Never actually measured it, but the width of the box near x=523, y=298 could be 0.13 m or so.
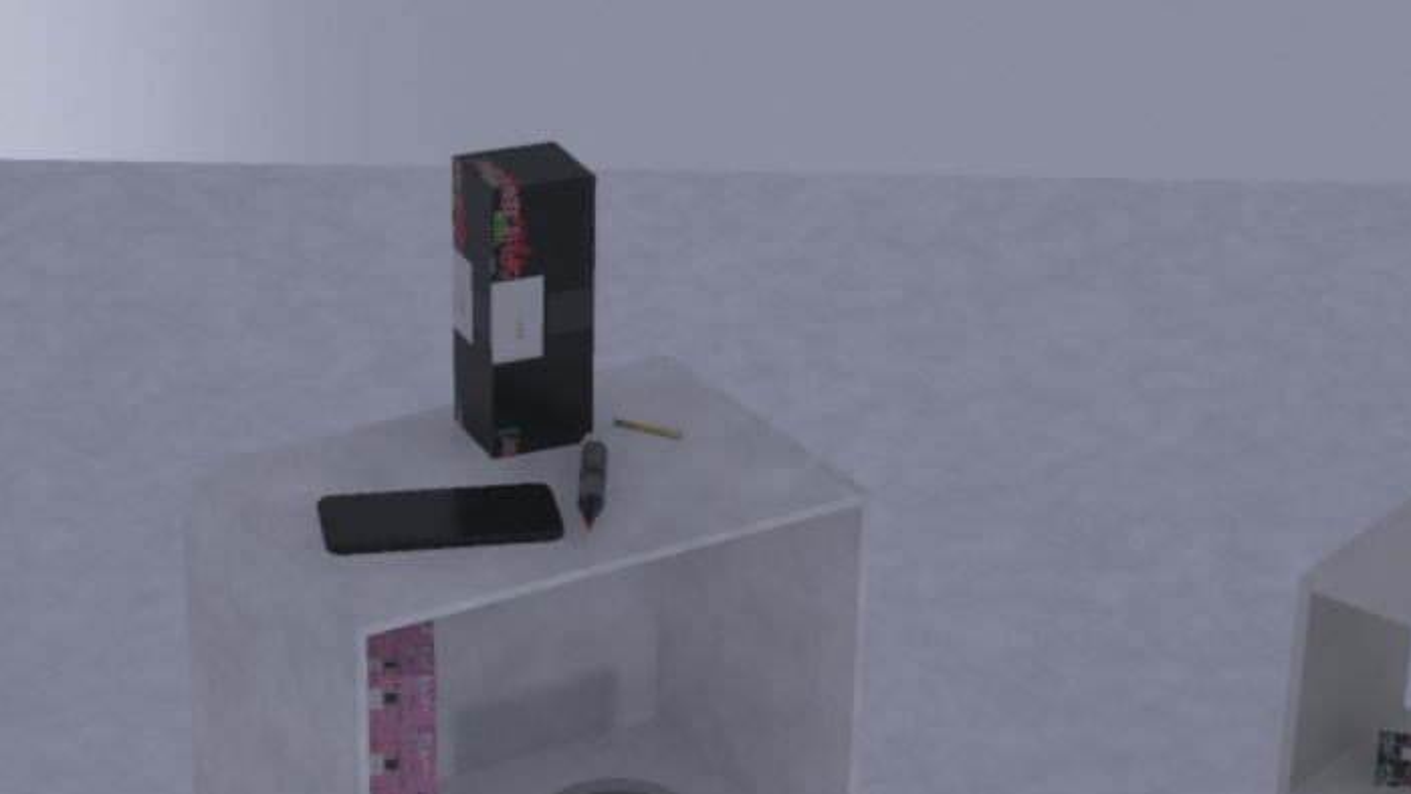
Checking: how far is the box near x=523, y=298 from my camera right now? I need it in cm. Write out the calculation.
True size ≈ 9.7 cm
Opposite edges: (455, 300), (594, 300)
Size in the image = 594 - 455 = 139 px
Focal length ≈ 3650 px
Depth = focal length · true size / size in the image = 3650 · 9.7 / 139 = 254.7 cm
